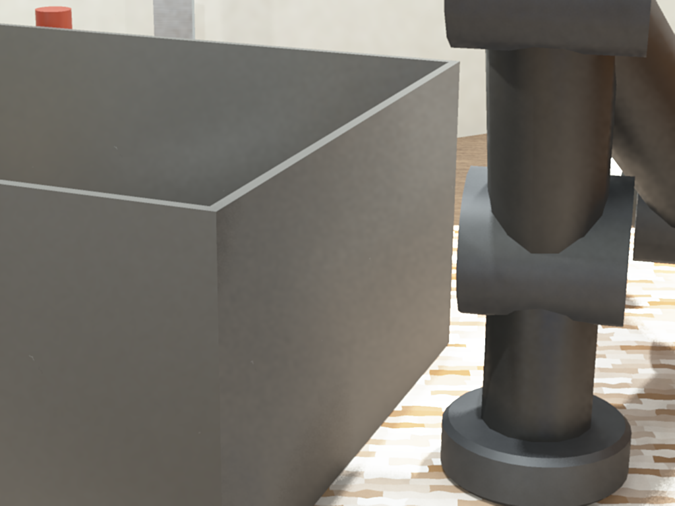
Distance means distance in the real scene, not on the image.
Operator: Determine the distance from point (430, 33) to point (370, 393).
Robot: 4318 millimeters
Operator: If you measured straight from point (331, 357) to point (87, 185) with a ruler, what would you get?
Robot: 396 millimeters
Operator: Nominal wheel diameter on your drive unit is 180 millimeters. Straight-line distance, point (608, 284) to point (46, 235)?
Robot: 317 millimeters
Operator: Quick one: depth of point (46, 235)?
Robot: 702 millimeters
